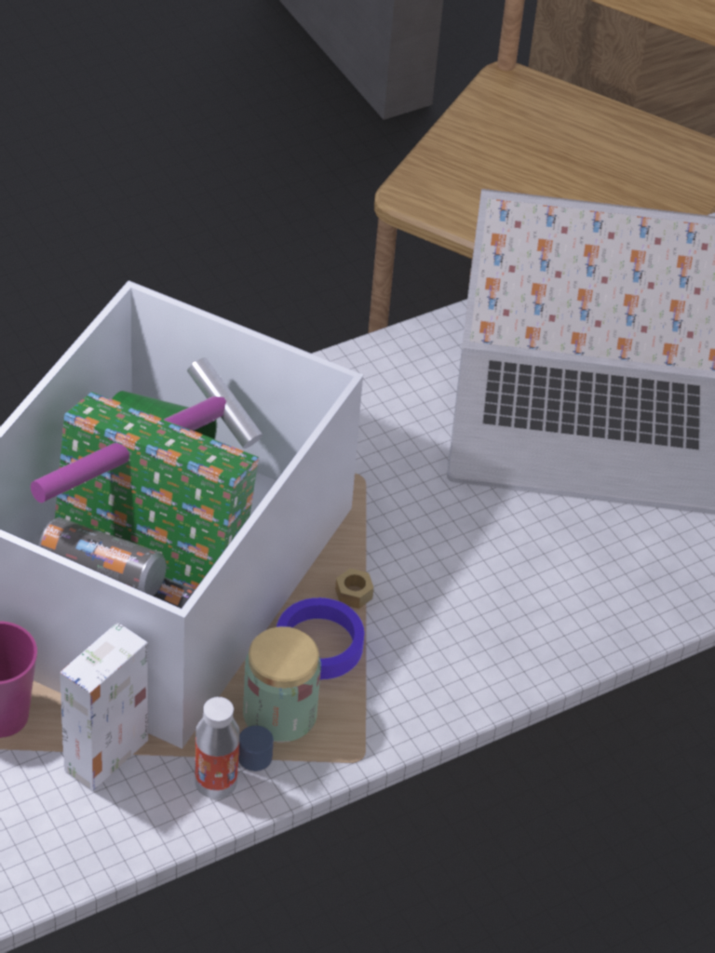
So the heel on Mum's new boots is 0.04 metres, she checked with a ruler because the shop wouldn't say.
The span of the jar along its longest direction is 0.12 metres.
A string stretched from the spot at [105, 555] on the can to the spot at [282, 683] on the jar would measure 0.24 metres.
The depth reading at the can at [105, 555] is 2.6 metres.
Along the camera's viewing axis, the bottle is 2.5 metres out.
